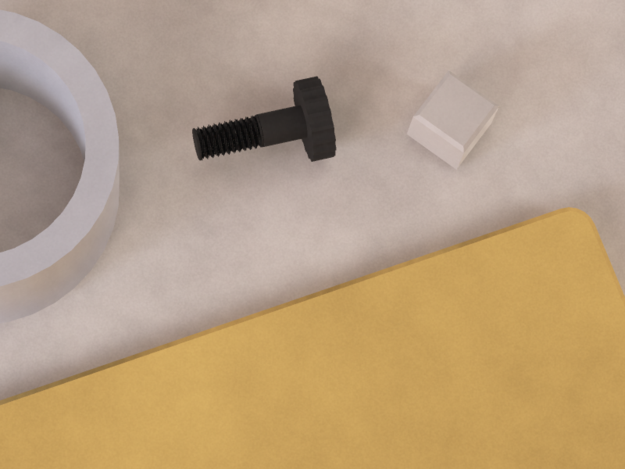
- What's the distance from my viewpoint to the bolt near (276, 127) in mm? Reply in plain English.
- The bolt near (276, 127) is at a depth of 801 mm.
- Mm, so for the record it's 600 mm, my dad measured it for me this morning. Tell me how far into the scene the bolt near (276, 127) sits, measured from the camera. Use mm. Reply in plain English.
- The distance from the camera to the bolt near (276, 127) is 600 mm.
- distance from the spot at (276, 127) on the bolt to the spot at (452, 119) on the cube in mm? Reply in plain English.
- Measured in 3D, the distance from the spot at (276, 127) on the bolt to the spot at (452, 119) on the cube is 46 mm.
